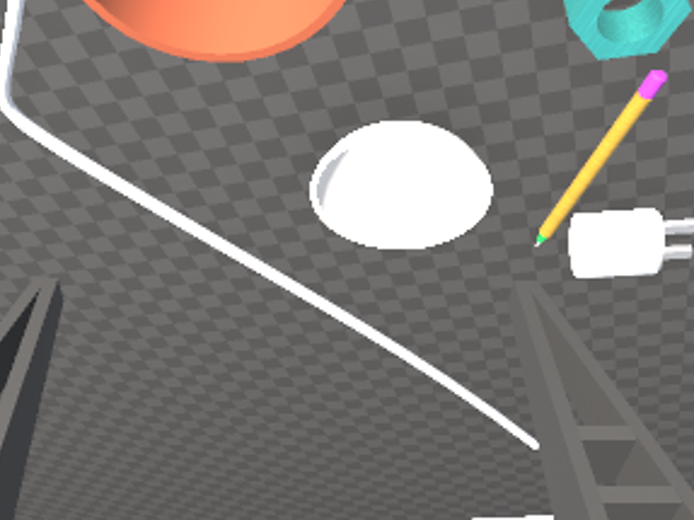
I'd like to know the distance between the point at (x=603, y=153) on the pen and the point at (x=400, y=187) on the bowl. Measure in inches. 3.9 in
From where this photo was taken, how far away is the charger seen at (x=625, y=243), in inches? 16.9 in
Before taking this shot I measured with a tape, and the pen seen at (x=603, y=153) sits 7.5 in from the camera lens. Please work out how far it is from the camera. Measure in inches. 7.5 in
